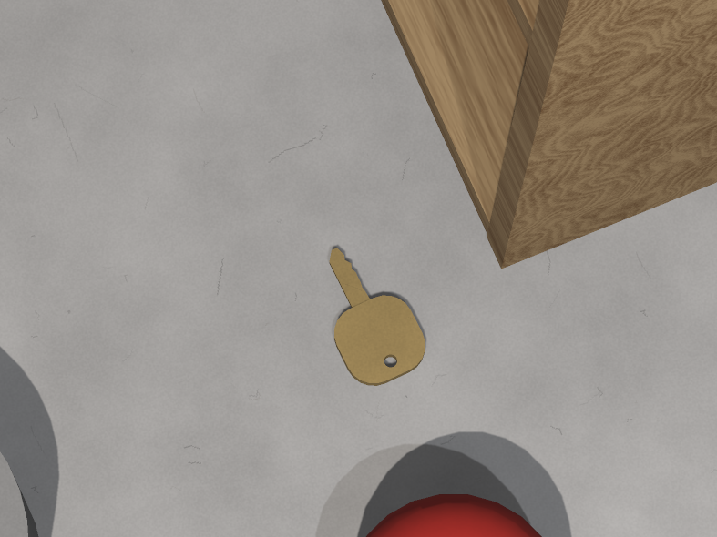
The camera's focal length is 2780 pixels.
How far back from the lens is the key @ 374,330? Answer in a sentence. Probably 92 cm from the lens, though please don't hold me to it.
I'd estimate 84.9 cm.
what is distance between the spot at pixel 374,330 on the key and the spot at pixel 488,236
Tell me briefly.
Close to 4.6 cm.
